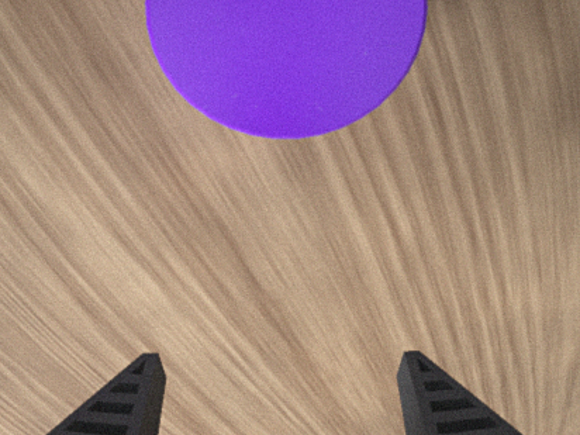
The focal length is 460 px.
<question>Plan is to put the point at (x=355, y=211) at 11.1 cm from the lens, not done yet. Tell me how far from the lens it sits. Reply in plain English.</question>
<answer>About 14.4 cm from the camera.</answer>
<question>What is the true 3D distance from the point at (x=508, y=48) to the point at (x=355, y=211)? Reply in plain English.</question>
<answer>Around 6.9 cm.</answer>
